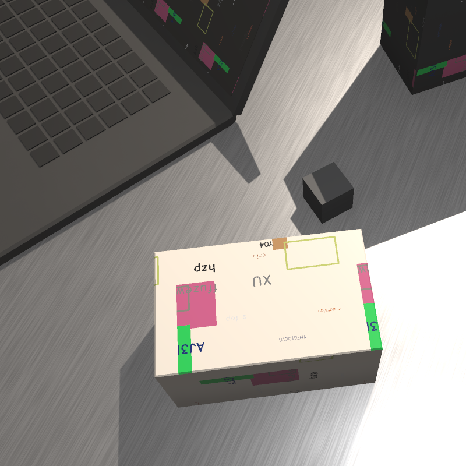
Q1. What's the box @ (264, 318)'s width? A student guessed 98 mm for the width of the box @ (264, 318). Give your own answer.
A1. 122 mm

